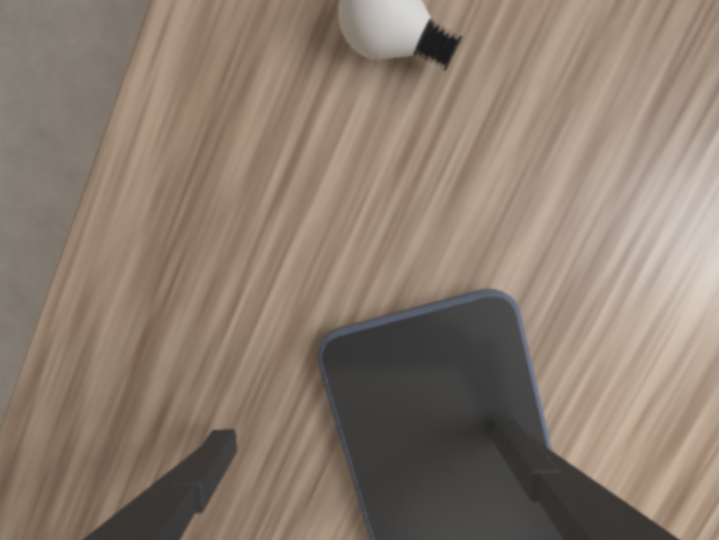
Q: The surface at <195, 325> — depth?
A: about 18.1 centimeters
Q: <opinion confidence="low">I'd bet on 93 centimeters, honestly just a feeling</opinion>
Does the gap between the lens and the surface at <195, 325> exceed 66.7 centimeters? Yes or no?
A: no
